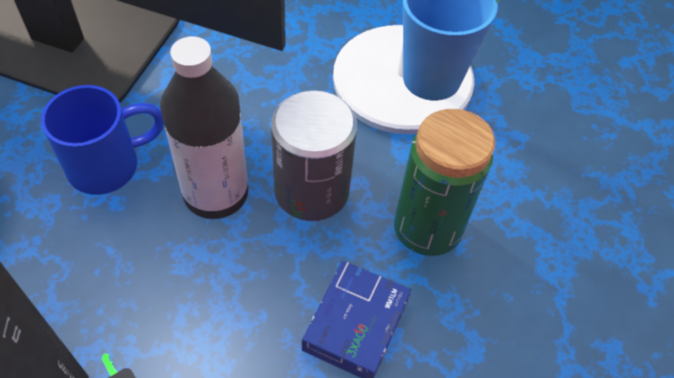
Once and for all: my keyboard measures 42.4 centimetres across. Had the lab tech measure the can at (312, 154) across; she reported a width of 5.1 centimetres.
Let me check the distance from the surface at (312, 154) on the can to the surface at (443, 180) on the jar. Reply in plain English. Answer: The vector from the surface at (312, 154) on the can to the surface at (443, 180) on the jar has a length of 8.1 centimetres.
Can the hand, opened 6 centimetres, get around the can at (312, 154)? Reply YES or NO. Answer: YES
